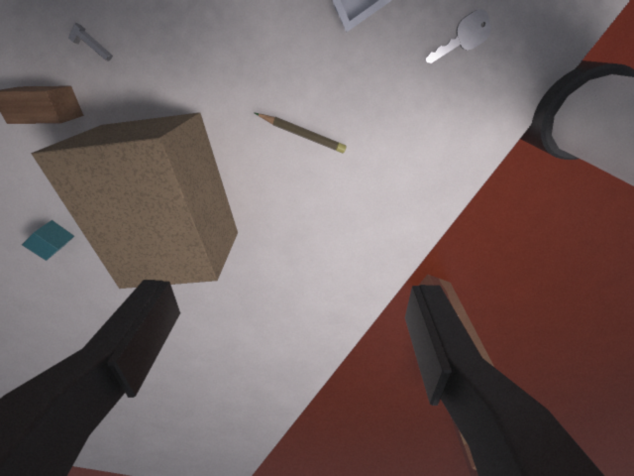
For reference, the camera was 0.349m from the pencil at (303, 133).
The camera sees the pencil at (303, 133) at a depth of 0.349m.
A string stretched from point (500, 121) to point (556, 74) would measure 0.064m.
